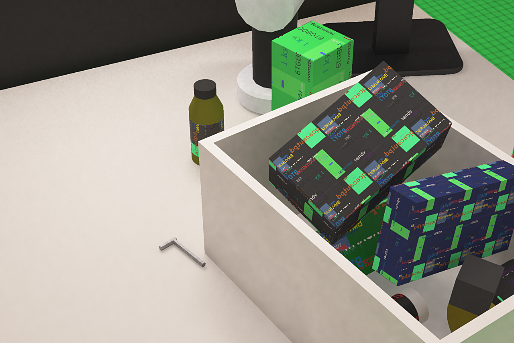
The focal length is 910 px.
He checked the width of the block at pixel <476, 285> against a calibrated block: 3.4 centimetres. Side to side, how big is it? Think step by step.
Real size = 3.4 cm (from the question)
So the width is 3.4 cm.
